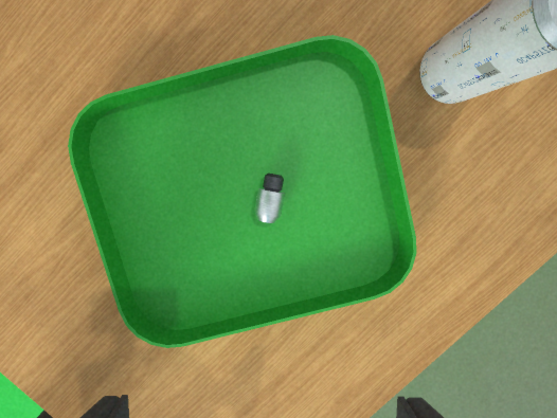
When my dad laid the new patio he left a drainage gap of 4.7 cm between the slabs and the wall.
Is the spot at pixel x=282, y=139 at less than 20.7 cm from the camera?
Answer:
No
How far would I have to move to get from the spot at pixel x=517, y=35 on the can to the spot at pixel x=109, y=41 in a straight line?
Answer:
My estimate is 28.4 cm.
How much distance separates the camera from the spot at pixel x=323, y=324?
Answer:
About 33.2 cm from the camera.
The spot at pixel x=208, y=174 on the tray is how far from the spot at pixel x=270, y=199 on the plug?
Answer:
Somewhere around 6.1 cm.
